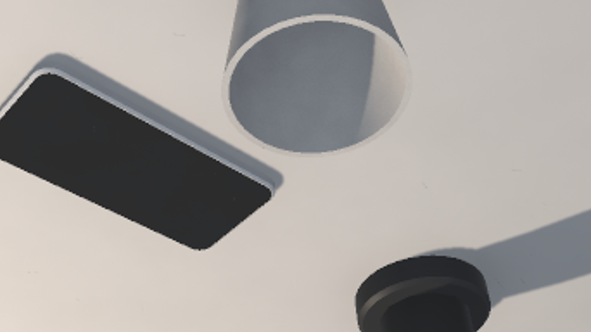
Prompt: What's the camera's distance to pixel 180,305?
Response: 641mm

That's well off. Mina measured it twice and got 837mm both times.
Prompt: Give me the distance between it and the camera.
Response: 837mm

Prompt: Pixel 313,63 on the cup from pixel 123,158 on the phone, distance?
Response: 175mm

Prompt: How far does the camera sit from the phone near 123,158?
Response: 681mm

